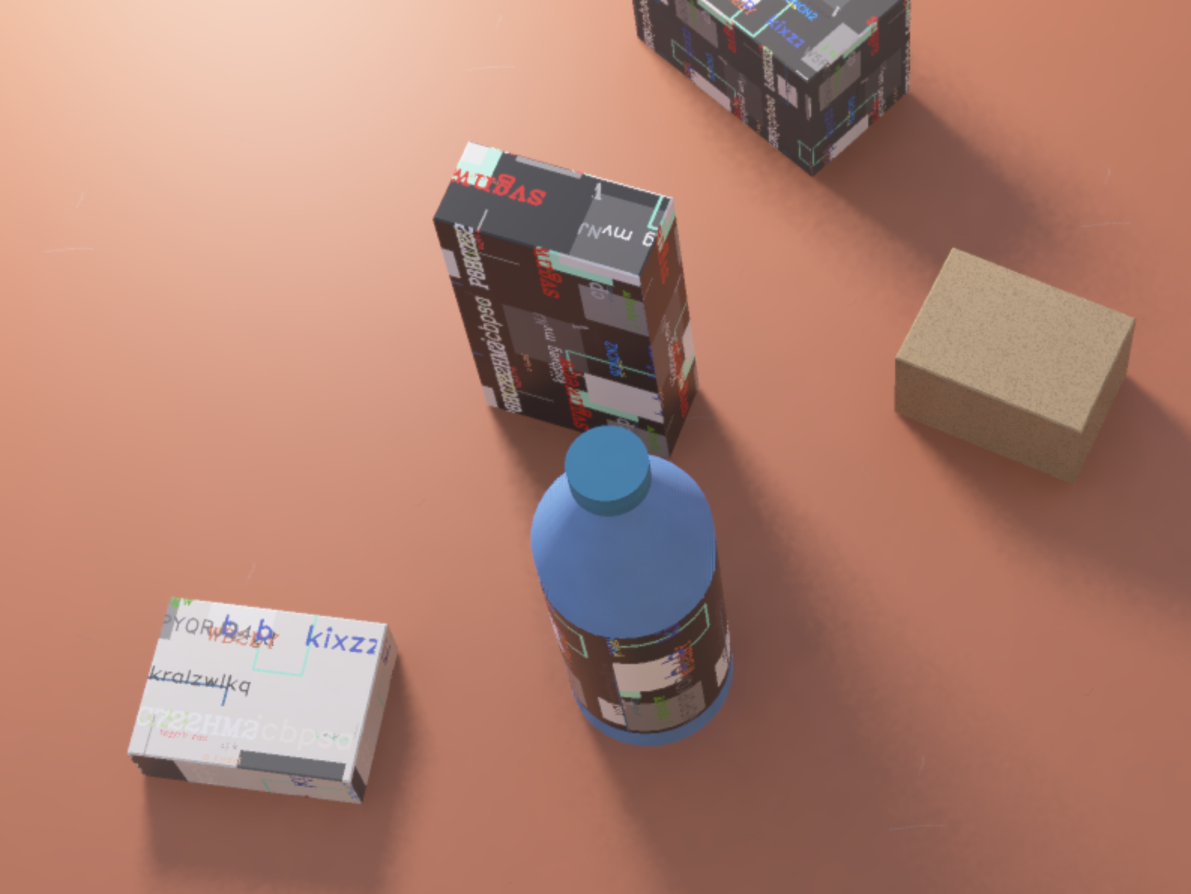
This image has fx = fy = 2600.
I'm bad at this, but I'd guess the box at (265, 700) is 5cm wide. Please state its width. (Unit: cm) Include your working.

Distance: about 107.3 cm
Endpoints: (146, 684), (382, 715)
Span in pixels = sqrt((382 - 146)^2 + (715 - 684)^2) = 238 px
Physical span = distance * span in pixels / focal length = 107.3 * 238 / 2600 = 9.8 cm
